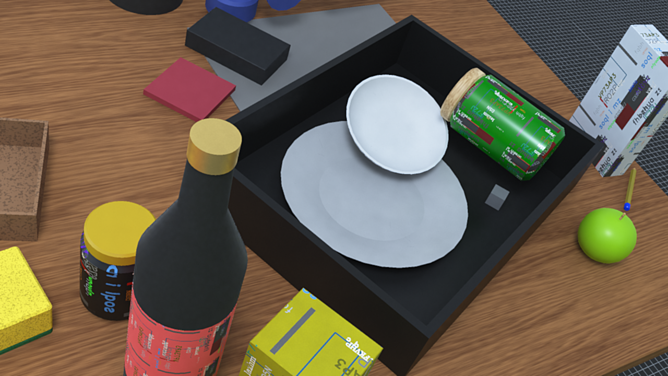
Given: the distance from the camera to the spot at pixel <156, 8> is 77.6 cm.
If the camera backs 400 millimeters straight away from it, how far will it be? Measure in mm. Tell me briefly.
Going by the figure you gave, it's 1176 millimeters.
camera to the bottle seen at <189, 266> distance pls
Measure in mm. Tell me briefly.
That's 381 millimeters.
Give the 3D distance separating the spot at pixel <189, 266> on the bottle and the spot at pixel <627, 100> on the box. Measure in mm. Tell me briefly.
531 millimeters
